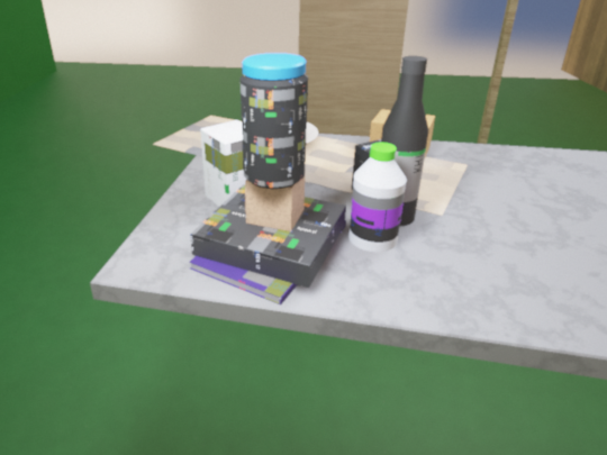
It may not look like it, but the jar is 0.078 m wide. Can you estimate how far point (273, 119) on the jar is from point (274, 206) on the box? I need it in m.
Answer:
Approx. 0.129 metres
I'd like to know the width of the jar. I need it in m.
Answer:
0.078 metres
